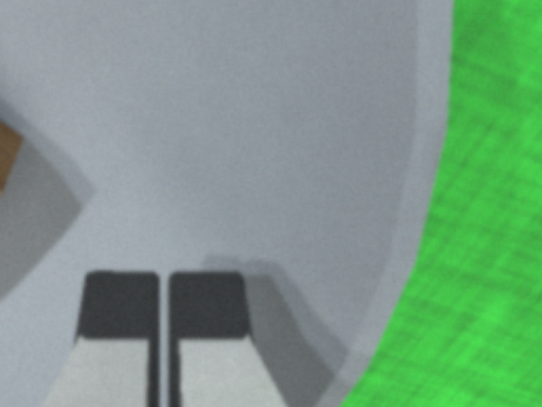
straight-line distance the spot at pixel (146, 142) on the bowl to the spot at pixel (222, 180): 16 mm
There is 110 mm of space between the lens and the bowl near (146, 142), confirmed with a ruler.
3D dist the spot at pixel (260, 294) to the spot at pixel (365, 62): 39 mm
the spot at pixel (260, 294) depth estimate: 100 mm
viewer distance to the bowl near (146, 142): 110 mm
